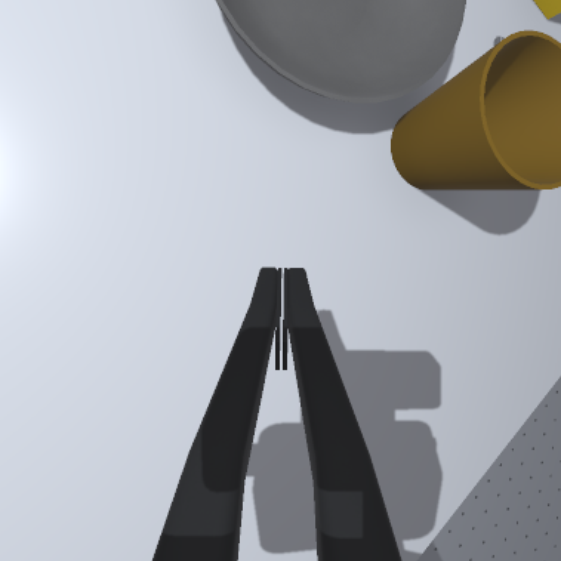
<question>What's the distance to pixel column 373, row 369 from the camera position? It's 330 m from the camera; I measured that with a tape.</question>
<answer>That 330 m doesn't fit this picture. I'd estimate 328 mm.</answer>
